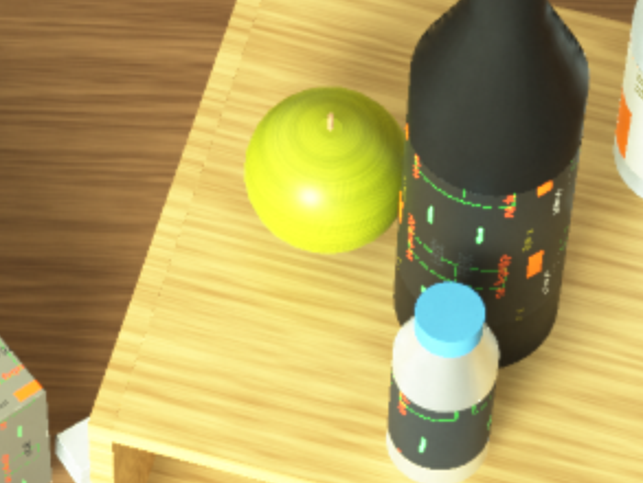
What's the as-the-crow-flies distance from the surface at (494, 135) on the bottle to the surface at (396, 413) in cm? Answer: Around 16 cm
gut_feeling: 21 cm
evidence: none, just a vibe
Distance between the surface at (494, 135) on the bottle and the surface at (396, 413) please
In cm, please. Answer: Around 16 cm
